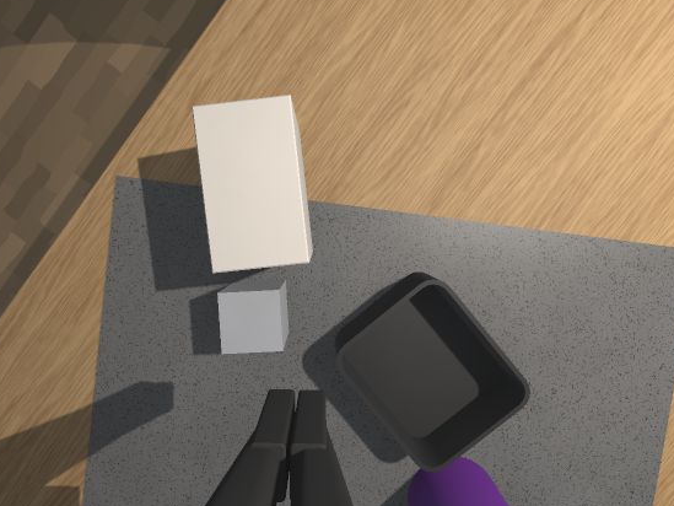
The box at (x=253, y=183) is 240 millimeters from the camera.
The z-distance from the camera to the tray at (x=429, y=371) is 359 millimeters.
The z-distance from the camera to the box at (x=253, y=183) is 240 millimeters.
